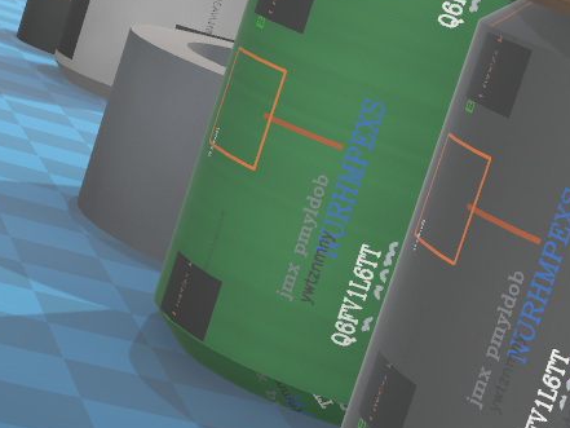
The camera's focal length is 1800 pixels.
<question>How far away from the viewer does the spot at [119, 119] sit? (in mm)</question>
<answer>453</answer>
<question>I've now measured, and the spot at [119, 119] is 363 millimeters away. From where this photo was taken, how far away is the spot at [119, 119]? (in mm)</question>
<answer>363</answer>
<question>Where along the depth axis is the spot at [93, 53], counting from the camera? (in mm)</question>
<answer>536</answer>
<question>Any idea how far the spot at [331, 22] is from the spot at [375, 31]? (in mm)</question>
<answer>8</answer>
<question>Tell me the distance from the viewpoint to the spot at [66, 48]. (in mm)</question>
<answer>545</answer>
